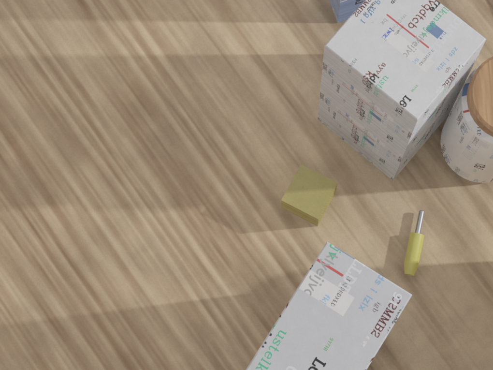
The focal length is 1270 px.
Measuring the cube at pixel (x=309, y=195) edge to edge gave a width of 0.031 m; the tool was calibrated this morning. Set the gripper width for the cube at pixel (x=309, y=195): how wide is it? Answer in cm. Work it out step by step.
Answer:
True span = 3.1 cm (as stated)
There's nothing to calculate: the width is 3.1 cm.
